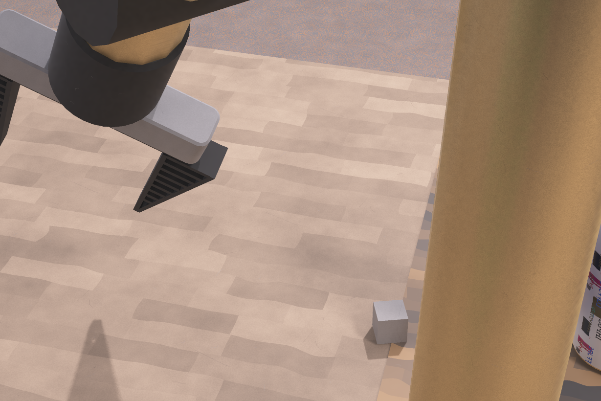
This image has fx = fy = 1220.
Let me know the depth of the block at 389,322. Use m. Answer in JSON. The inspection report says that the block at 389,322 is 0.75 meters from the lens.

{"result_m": 0.75}

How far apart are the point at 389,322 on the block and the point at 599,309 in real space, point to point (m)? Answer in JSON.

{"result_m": 0.126}

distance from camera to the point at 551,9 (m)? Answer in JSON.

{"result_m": 0.341}

